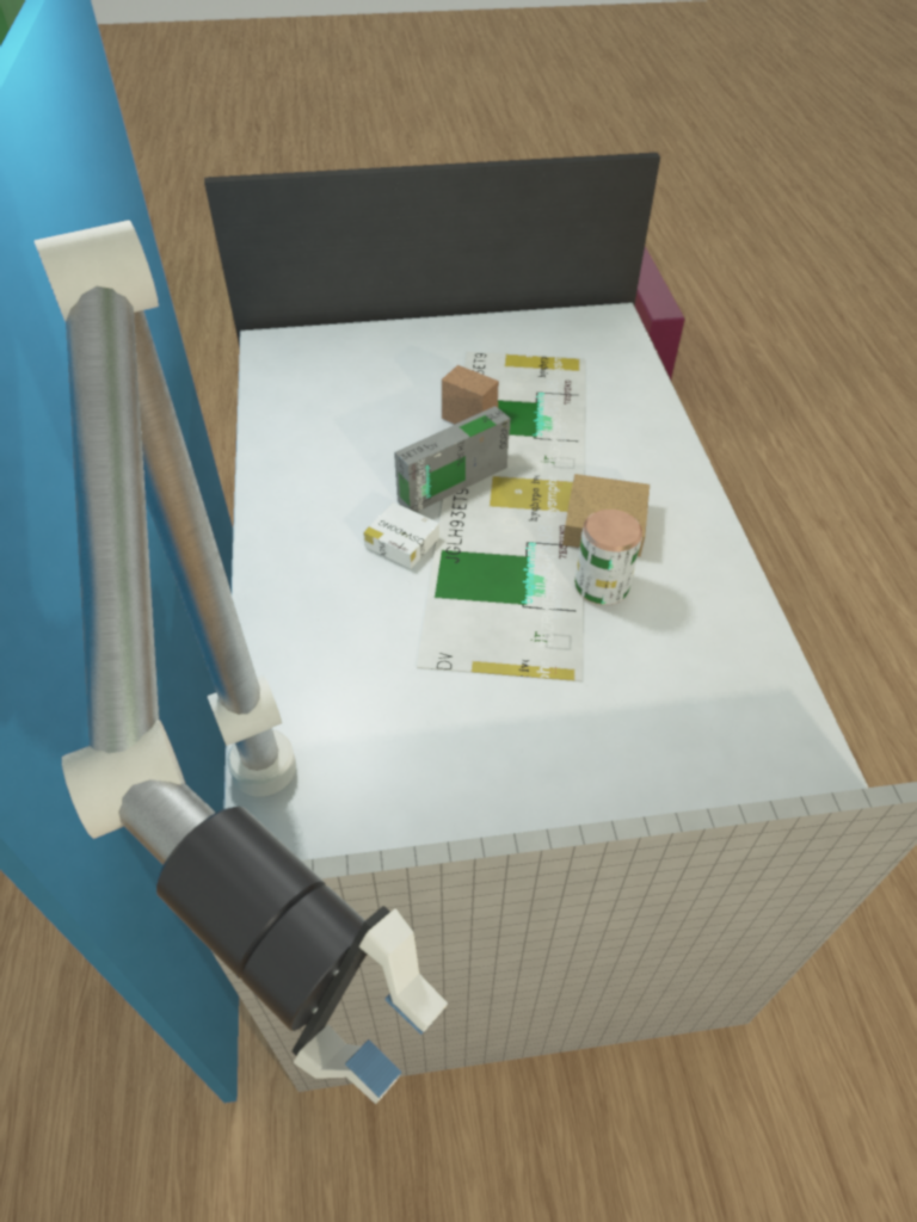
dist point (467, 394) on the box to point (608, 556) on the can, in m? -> 0.404 m
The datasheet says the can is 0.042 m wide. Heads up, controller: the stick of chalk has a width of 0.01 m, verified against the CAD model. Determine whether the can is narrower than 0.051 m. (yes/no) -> yes
